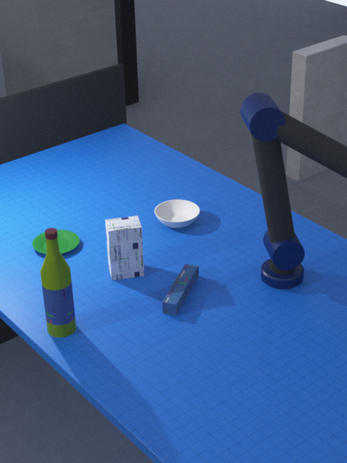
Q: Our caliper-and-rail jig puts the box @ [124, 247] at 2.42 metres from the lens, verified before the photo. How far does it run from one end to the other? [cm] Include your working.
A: Depth ≈ 242.0 cm (from the question)
Edges: (123, 217), (127, 277)
Span in the image = √((127 − 123)² + (277 − 217)²) = 60 px
Focal length ≈ 850 px
Actual span = depth × span in the image / focal length = 242.0 × 60 / 850 = 17.1 cm
